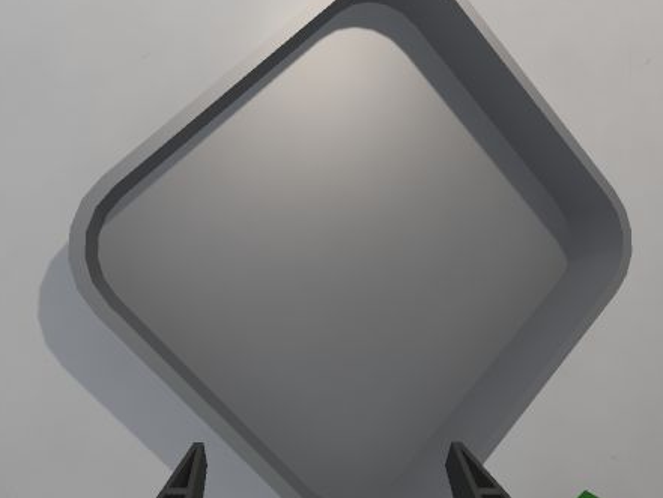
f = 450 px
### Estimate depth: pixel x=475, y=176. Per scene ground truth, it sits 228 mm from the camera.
The answer is 228 mm.

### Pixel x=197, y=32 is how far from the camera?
Depth: 185 mm.

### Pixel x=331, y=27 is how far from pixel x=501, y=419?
I get 184 mm.

